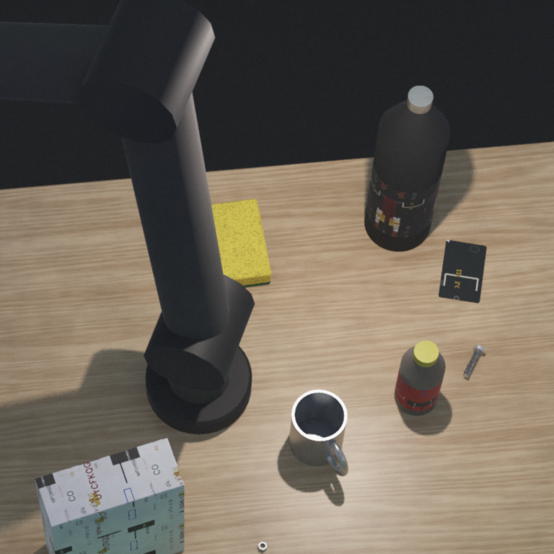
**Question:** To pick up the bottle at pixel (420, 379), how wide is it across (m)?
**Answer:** 0.05 m

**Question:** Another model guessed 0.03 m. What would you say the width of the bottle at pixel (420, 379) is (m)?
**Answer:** 0.05 m

